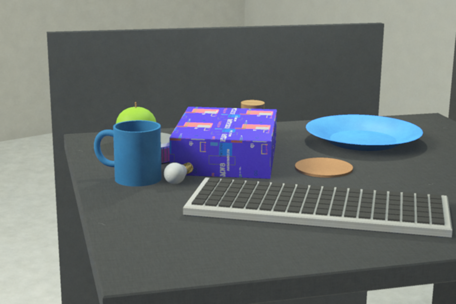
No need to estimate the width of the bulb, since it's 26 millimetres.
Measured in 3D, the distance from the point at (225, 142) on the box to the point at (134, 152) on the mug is 131 millimetres.
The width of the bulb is 26 millimetres.
